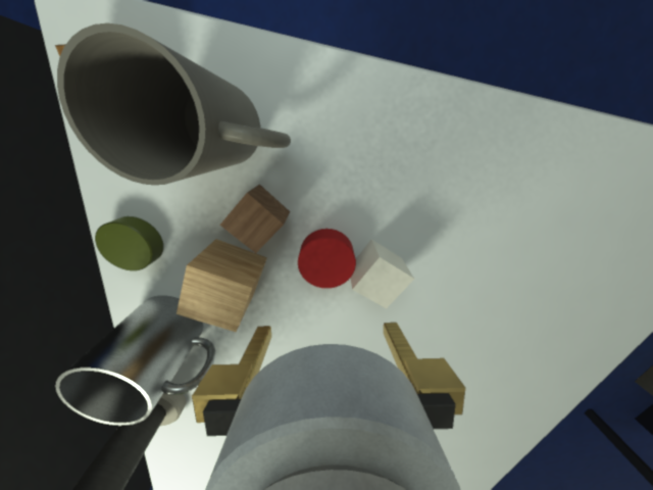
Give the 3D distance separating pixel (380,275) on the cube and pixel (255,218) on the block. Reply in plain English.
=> The straight-line distance between pixel (380,275) on the cube and pixel (255,218) on the block is 13.2 cm.
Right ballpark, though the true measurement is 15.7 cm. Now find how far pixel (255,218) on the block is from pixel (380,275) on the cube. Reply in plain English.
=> From pixel (380,275) on the cube to pixel (255,218) on the block it is 15.7 cm.
